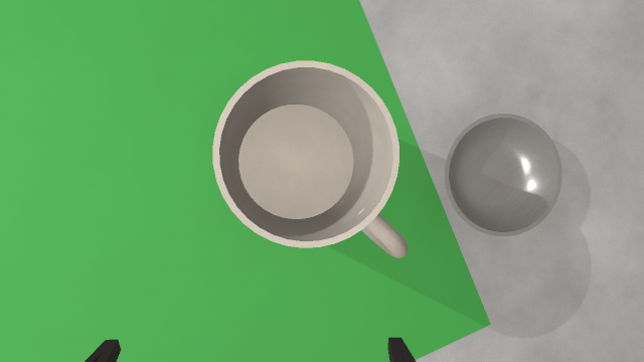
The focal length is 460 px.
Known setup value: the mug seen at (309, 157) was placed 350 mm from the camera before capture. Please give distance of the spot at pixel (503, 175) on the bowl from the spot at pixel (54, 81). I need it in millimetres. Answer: 346
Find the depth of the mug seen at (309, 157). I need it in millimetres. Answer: 350
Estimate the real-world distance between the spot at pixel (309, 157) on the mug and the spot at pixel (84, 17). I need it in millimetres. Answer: 193
